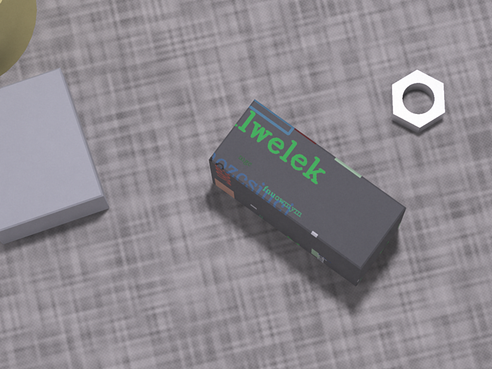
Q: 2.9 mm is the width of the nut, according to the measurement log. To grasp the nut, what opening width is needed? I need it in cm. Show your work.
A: 2.9 mm can't be right, so I'll go by the picture.
Distance from the camera ~ 90.9 cm
Edges: (391, 88), (443, 115)
Span in pixels = sqrt((443 - 391)**2 + (115 - 88)**2) = 59 px
Focal length ~ 1820 px
Real span = distance from the camera * span in pixels / focal length = 90.9 * 59 / 1820 = 2.9 cm
